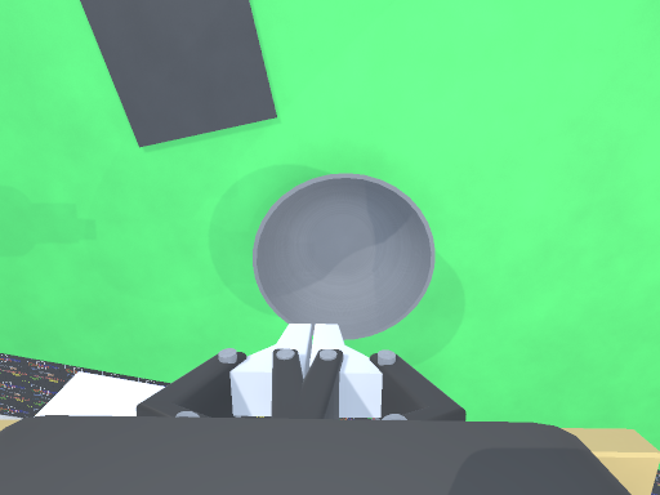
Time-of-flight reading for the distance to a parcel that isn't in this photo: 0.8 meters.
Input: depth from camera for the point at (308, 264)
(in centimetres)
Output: 27.2
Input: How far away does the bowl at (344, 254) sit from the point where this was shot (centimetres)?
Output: 27
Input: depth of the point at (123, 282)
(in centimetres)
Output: 28.3
